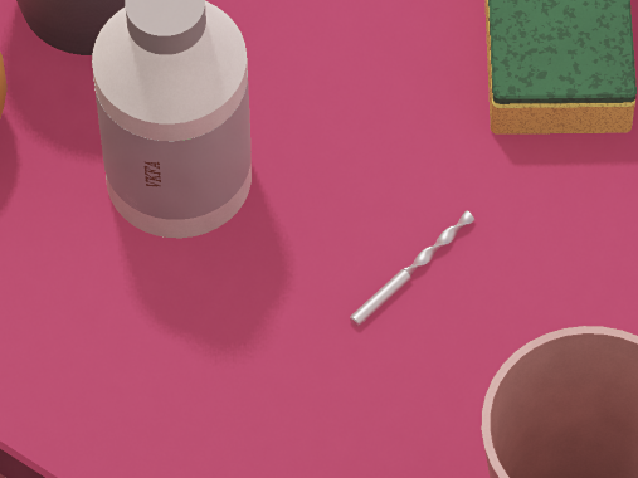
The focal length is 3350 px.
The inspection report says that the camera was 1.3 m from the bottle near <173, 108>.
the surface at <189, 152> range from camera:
1.3 m
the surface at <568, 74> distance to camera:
1.4 m
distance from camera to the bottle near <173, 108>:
1.3 m
